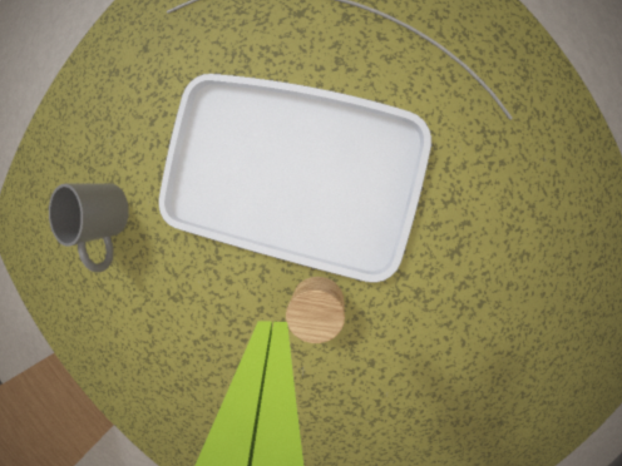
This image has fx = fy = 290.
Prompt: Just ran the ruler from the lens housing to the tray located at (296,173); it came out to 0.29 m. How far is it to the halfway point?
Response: 0.145 m

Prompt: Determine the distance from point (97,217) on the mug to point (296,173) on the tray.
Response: 0.226 m

